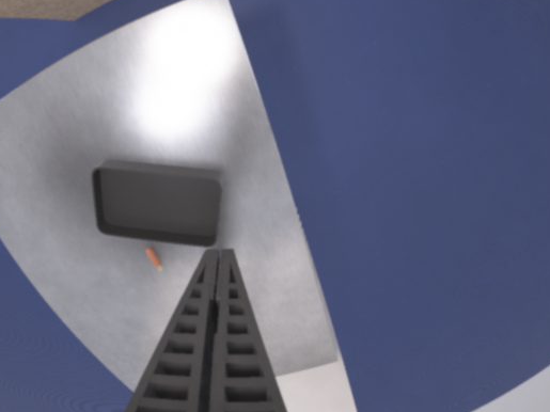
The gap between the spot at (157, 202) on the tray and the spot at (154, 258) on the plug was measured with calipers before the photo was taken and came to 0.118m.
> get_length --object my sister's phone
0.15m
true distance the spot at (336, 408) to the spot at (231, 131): 0.688m
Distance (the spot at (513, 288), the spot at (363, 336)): 1.444m
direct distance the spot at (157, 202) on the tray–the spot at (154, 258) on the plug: 0.118m
